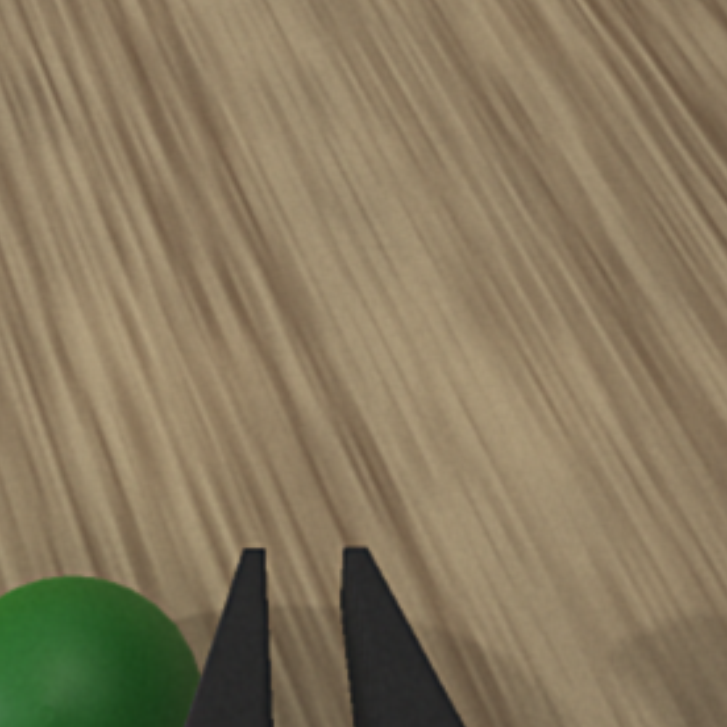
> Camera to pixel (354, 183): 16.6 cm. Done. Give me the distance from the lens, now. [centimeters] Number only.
16.6
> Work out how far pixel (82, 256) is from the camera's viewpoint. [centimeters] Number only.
15.1
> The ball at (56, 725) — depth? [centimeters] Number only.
9.2
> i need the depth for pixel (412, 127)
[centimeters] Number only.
17.3
